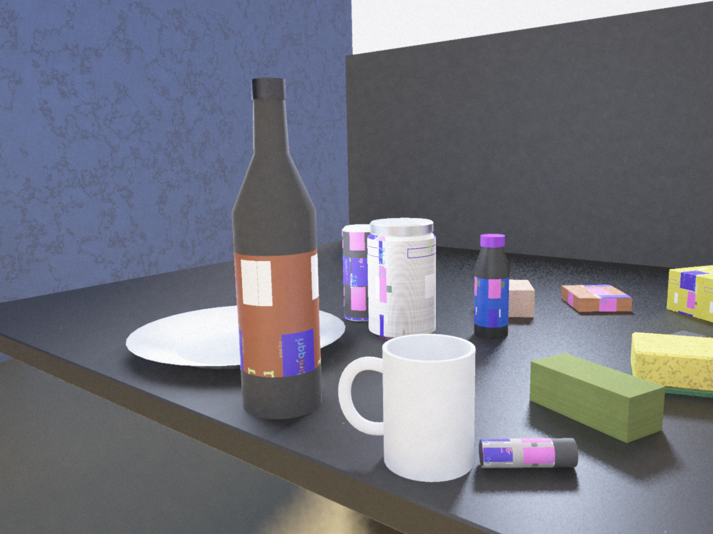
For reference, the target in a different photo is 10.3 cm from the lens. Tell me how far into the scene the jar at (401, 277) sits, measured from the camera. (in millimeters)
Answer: 780
